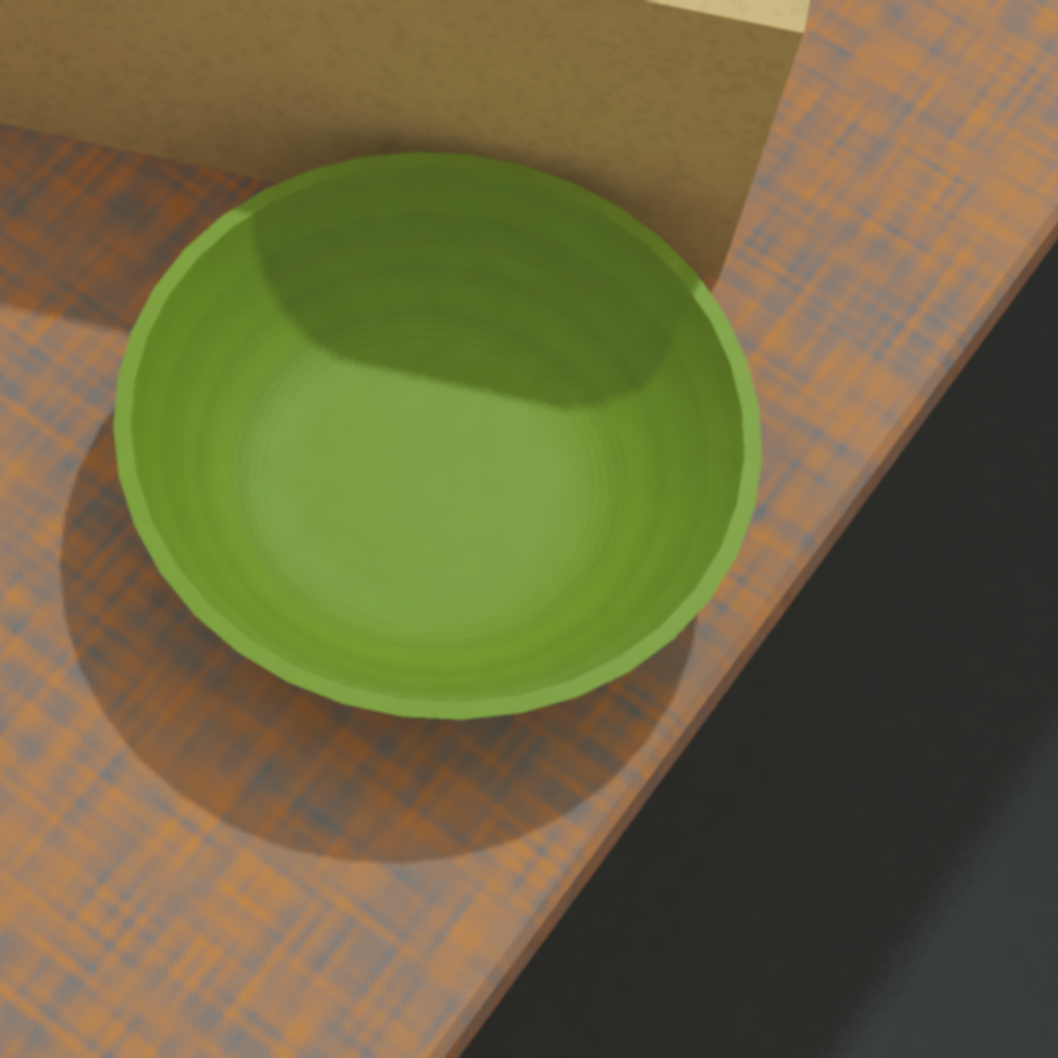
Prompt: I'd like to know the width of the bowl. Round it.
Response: 4in, roughly.

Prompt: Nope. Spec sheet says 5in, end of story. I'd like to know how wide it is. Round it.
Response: 5in, as you mentioned.

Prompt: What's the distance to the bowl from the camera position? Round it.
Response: That's 19in.

